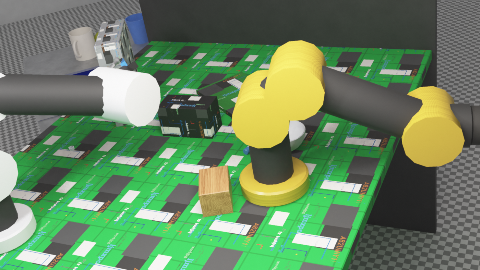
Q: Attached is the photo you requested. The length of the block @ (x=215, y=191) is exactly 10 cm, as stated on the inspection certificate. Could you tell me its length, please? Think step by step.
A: Real size = 10.0 cm (as stated)
So the length is 10.0 cm.
